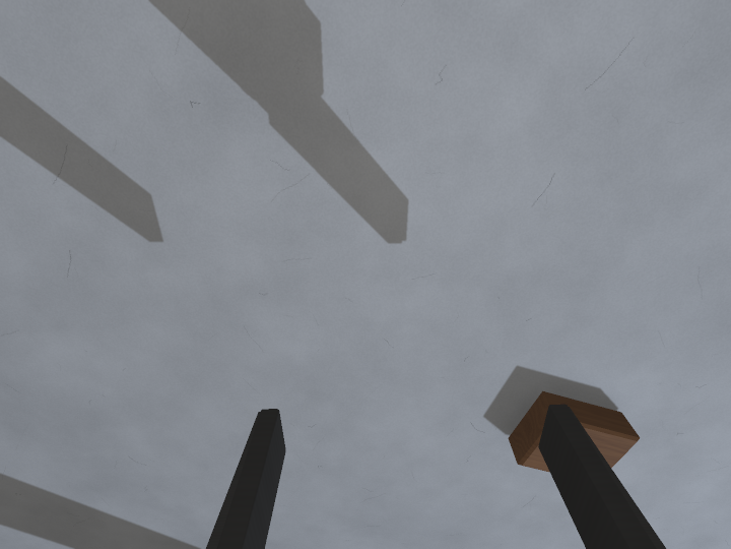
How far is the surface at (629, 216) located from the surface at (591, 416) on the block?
9.5 cm or so.
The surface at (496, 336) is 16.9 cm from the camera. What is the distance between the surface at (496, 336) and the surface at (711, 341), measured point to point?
I get 9.3 cm.
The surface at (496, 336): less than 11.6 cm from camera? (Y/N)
N
